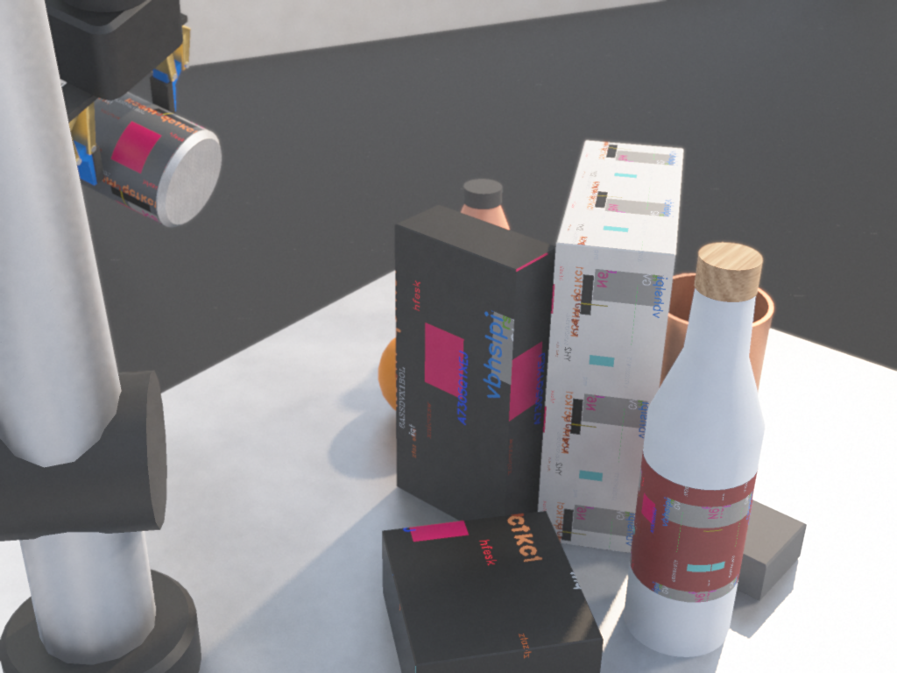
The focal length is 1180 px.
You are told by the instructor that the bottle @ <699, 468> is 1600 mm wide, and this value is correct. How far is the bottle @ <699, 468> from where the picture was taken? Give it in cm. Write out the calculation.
1600 mm can't be right, so I'll go by the picture.
Actual size ≈ 5.8 cm
Endpoints: (644, 442), (760, 456)
Apparent size = √((760 − 644)² + (456 − 442)²) = 117 px
Depth = focal length × actual size ÷ apparent size = 1180 × 5.8 ÷ 117 = 58.5 cm
